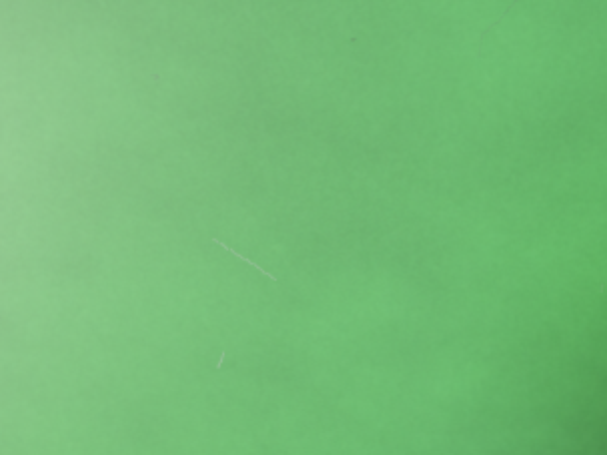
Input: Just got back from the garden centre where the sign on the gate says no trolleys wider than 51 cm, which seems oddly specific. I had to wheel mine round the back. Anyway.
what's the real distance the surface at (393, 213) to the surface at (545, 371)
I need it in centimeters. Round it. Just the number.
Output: 6
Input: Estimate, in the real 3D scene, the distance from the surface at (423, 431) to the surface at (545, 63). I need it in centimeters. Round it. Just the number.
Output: 11
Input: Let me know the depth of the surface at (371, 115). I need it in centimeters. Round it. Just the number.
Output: 22
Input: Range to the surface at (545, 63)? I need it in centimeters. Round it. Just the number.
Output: 21
